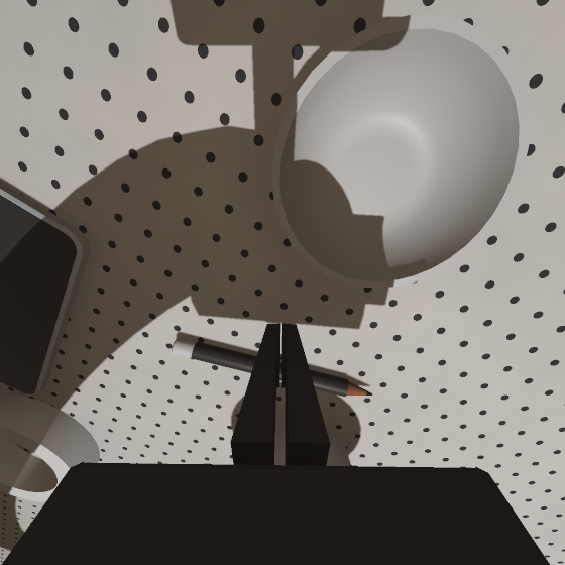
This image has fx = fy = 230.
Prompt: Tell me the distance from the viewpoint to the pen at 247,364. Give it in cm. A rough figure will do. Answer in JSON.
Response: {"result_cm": 15}

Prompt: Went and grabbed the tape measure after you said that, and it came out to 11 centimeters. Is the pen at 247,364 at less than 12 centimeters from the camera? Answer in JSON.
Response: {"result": true}

